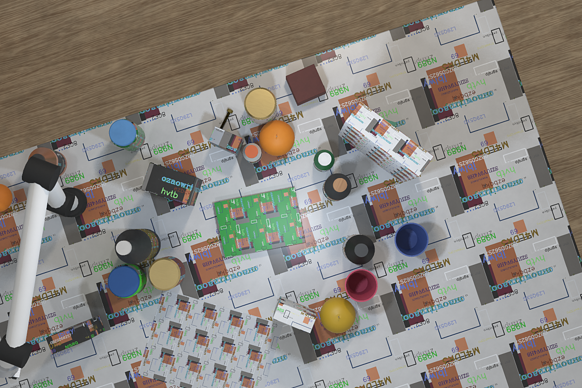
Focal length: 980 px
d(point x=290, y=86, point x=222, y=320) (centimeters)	58
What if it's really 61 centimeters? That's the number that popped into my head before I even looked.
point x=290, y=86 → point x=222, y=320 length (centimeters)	58
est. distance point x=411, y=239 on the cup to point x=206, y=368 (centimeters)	57
